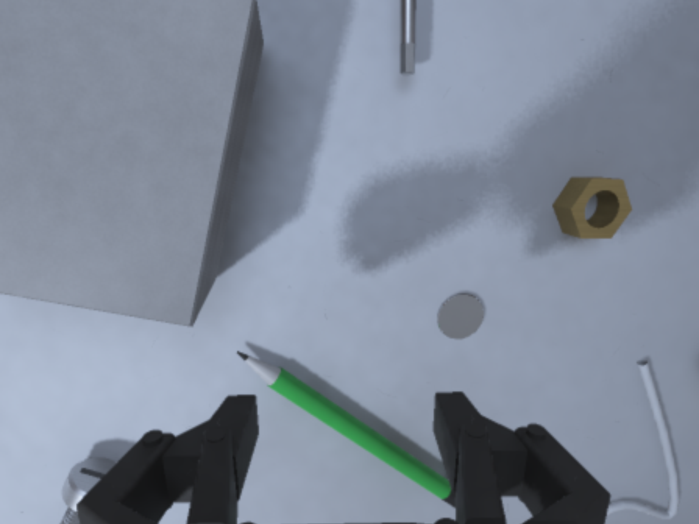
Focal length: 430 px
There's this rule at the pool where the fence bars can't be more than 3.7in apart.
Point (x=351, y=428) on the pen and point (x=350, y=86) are 5.8in apart.
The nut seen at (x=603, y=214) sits 7.6in from the camera.
